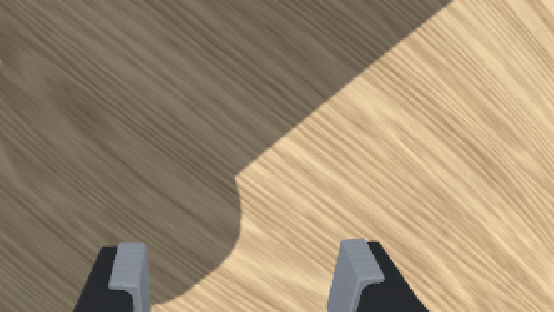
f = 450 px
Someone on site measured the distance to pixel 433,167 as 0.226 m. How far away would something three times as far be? 0.678 m
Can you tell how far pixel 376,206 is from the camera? Approximately 0.22 m
